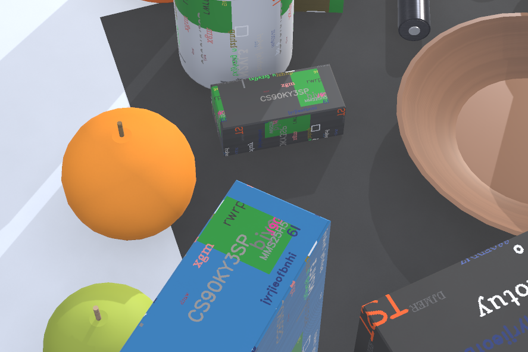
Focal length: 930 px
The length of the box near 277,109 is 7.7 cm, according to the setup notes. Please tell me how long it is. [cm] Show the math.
True span = 7.7 cm (from the question)
Answer: 7.7 cm
